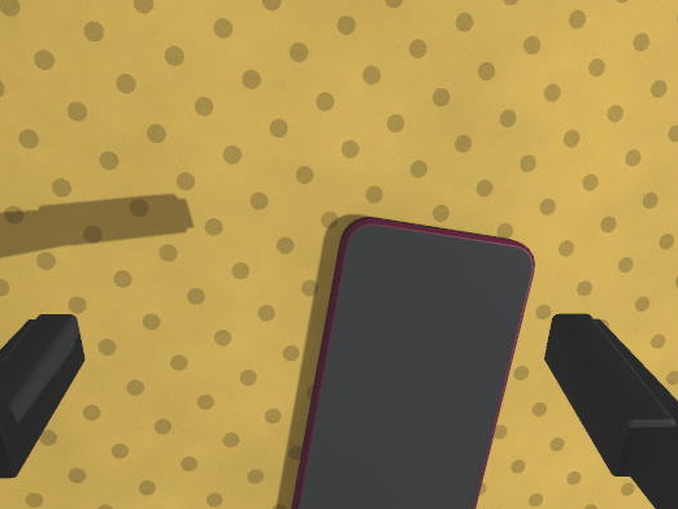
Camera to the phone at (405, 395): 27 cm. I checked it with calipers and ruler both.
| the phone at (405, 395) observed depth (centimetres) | 27 |
